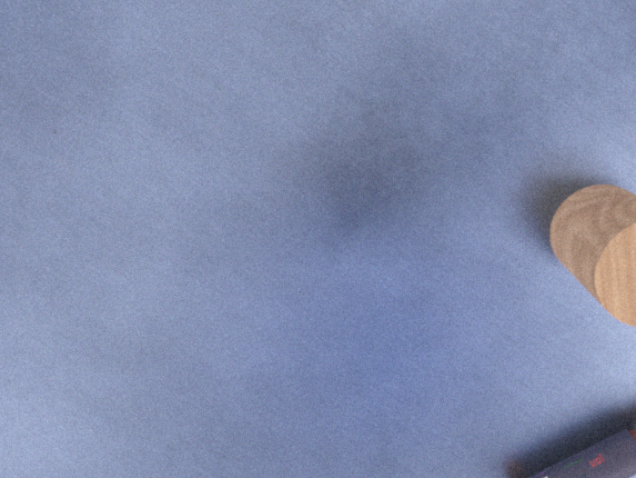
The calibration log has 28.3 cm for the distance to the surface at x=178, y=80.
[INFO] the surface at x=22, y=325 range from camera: 32.4 cm
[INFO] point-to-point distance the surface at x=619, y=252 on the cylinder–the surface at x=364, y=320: 12.4 cm
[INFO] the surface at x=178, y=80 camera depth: 28.3 cm
